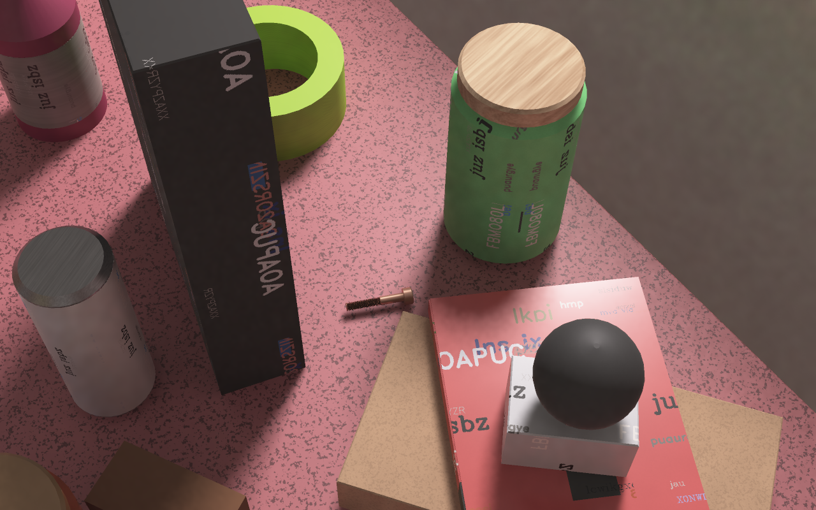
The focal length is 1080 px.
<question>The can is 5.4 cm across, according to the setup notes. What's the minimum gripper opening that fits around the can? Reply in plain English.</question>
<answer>Measured across, the can comes to 5.4 cm.</answer>
